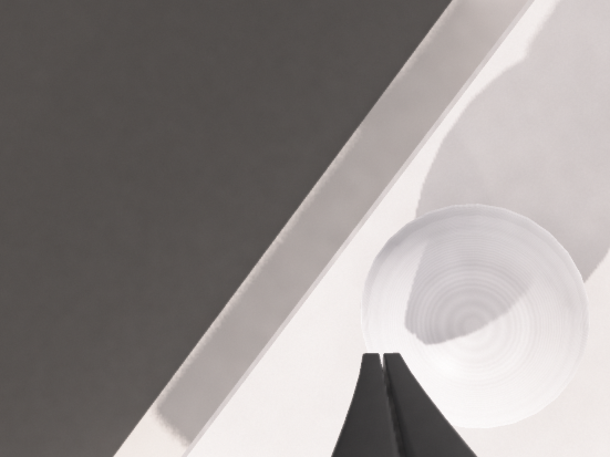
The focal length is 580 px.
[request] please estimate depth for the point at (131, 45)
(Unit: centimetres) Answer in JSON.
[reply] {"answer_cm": 38.4}
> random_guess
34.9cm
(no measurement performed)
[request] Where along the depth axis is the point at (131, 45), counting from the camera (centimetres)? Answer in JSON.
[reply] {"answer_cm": 38.4}
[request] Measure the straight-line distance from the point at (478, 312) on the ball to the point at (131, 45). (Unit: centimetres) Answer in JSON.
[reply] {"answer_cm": 33.3}
